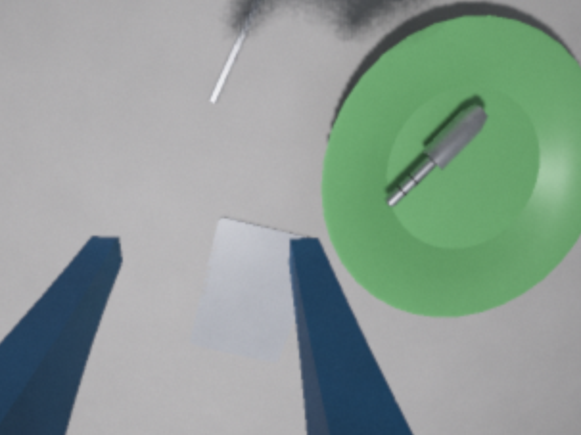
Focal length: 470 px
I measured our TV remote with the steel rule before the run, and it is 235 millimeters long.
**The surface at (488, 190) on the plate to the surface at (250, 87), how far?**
132 millimeters.

